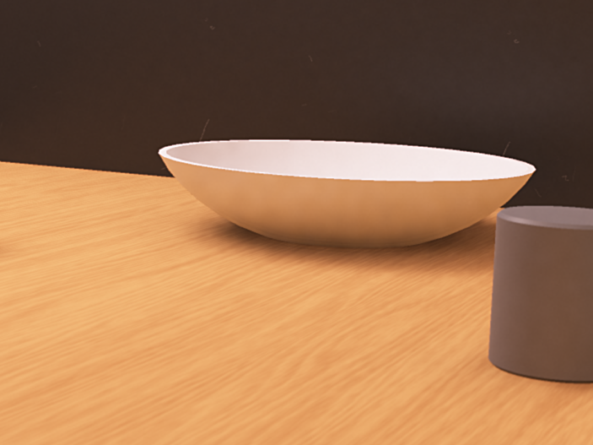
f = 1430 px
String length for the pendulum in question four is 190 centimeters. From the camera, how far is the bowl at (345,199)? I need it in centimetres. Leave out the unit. 55.3
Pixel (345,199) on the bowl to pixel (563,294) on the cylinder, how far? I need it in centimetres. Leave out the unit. 18.2
